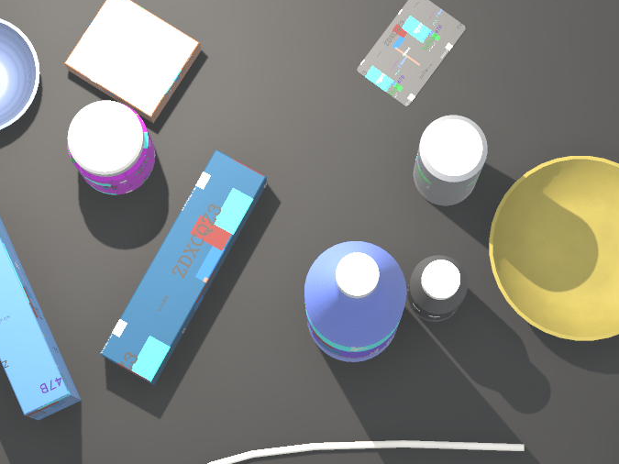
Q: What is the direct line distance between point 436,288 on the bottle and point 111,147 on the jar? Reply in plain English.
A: From point 436,288 on the bottle to point 111,147 on the jar it is 0.28 metres.
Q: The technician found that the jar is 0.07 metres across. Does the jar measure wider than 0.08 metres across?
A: No.
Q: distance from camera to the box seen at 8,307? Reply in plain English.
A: The distance between the lens and the box seen at 8,307 is 1.87 metres.
